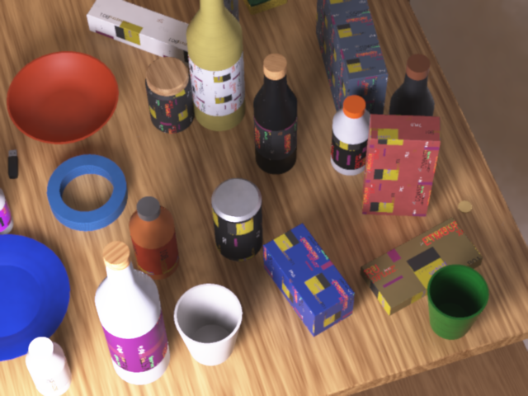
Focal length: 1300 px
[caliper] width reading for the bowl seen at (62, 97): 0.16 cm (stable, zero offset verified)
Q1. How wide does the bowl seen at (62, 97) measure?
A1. 0.16 cm can't be right. It looks like about 0.16 meters.

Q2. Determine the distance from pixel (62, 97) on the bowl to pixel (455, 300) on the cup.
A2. Approx. 0.65 meters

